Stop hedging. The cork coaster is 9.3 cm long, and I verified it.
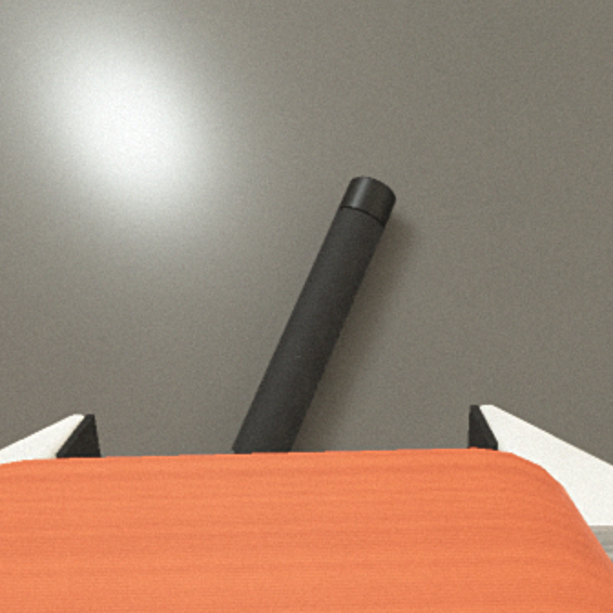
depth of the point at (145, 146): around 27.6 cm
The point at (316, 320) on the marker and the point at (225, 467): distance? around 14.5 cm
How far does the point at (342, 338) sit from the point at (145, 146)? around 11.8 cm
